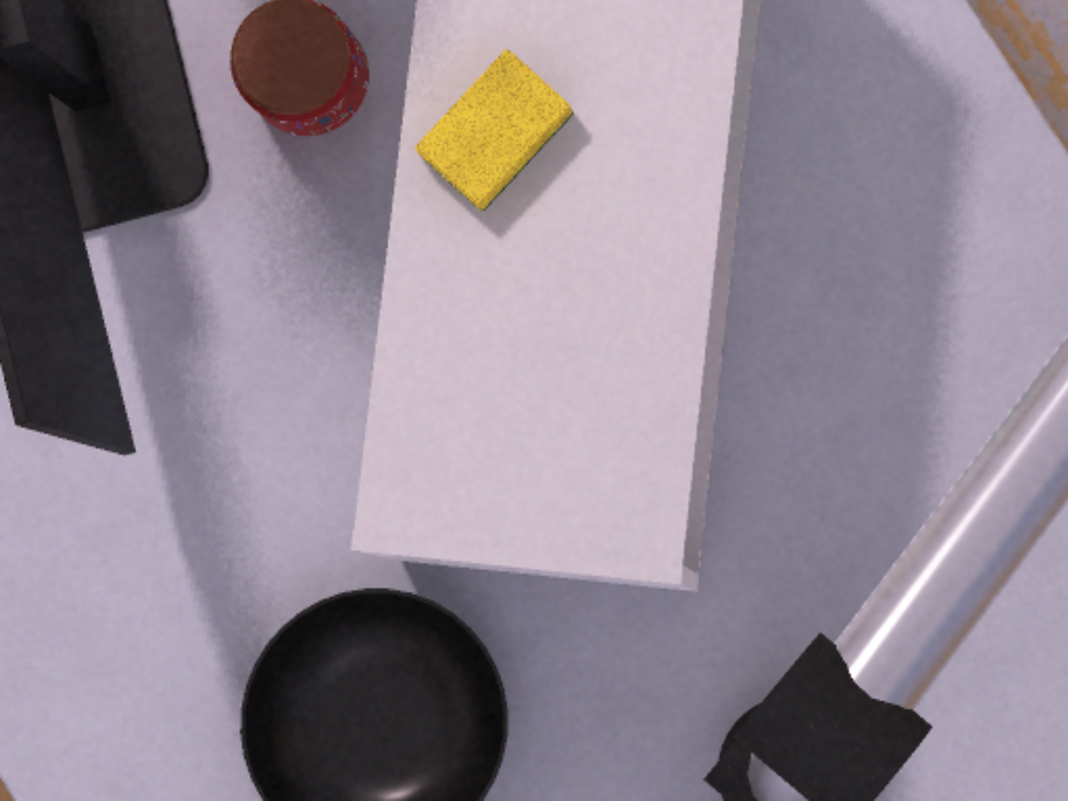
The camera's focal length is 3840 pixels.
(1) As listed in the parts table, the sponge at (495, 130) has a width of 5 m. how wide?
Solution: It looks closer to 0.06 m, so I'd double-check that 5 m.
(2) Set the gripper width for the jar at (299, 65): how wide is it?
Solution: ~0.1 m
